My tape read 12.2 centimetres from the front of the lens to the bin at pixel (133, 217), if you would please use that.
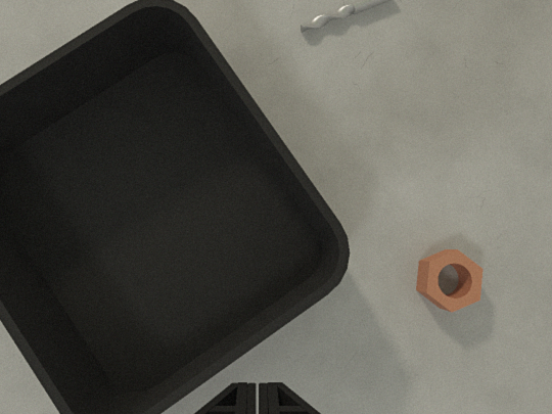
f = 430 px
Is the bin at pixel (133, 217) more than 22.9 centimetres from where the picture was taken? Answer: Nope.
